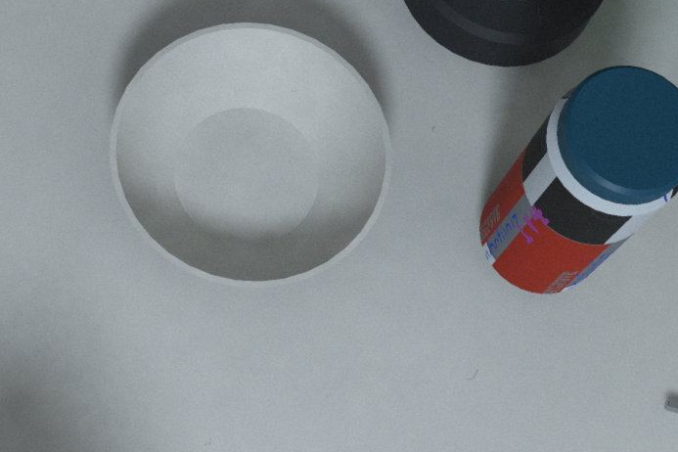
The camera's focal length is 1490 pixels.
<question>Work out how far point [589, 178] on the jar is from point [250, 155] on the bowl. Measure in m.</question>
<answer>approx. 0.197 meters</answer>
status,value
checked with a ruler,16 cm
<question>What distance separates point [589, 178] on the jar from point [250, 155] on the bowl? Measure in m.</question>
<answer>0.16 meters</answer>
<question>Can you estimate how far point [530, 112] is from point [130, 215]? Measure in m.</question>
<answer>approx. 0.177 meters</answer>
